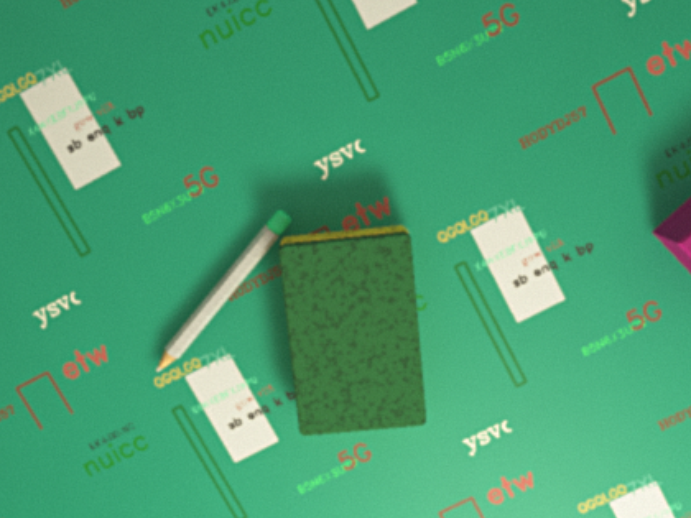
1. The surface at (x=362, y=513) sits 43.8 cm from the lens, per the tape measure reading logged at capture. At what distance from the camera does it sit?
43.8 cm
